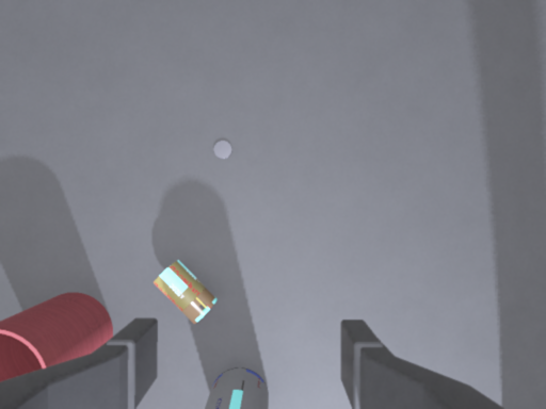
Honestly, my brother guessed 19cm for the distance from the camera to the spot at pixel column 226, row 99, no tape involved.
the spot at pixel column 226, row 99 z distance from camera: 29.5cm
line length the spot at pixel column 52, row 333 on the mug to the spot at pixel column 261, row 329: 19.6cm
